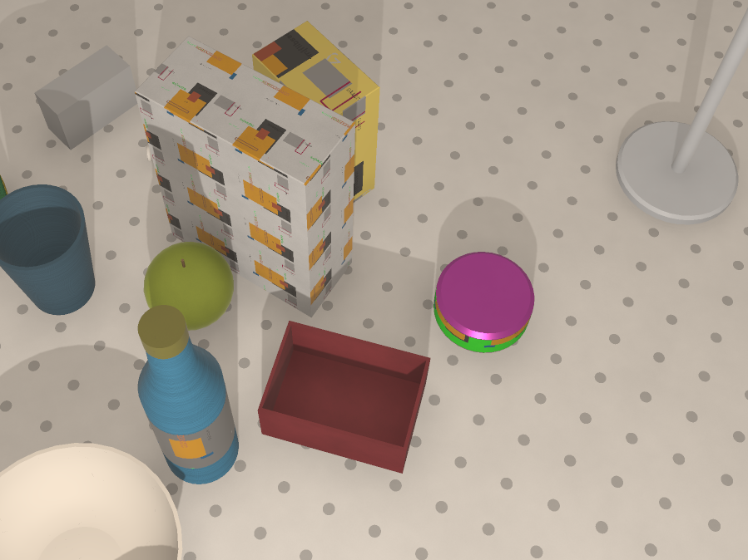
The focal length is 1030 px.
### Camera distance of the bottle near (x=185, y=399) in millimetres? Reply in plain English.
The bottle near (x=185, y=399) has a depth from the camera of 698 millimetres.

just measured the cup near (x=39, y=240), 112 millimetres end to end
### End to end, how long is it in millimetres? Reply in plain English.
The longest visible dimension of the cup near (x=39, y=240) is 112 millimetres.

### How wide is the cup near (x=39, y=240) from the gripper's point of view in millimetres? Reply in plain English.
For the cup near (x=39, y=240), the width is 77 millimetres.

